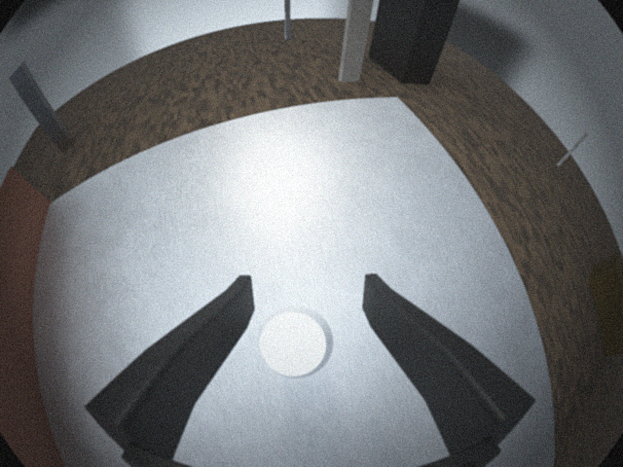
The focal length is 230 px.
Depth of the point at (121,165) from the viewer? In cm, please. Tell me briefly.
Roughly 31.5 centimeters from the viewpoint.

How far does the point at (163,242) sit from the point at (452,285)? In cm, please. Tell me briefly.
Roughly 37.1 centimeters.

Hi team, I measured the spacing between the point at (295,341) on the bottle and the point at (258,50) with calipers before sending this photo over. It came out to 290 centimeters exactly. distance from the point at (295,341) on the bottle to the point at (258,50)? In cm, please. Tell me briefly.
It comes to 290 centimeters.

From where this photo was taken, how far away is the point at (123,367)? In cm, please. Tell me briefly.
The depth is 18.2 centimeters.

